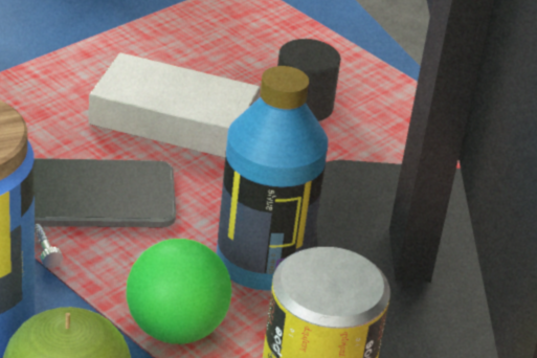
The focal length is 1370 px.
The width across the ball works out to 6.4 cm.
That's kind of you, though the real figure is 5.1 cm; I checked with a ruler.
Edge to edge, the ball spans 5.1 cm.
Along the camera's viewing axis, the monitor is 59.7 cm out.
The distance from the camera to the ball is 66.7 cm.
